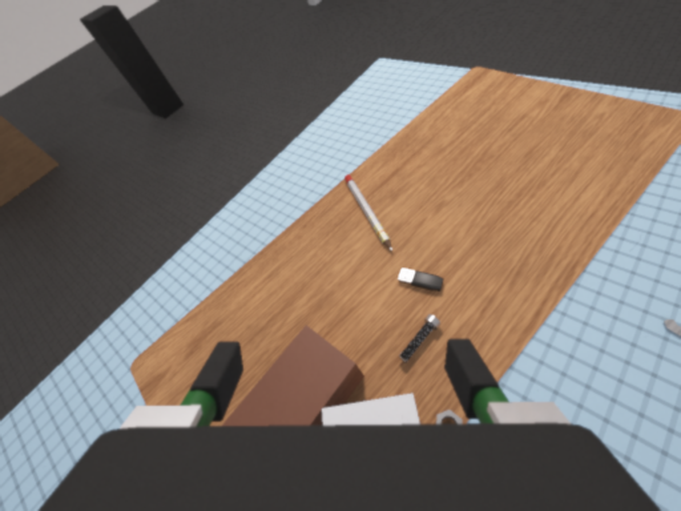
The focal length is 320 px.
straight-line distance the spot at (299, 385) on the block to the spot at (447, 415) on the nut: 4 inches
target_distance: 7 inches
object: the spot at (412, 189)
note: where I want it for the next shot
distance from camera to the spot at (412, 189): 13.7 inches
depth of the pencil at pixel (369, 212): 13.2 inches
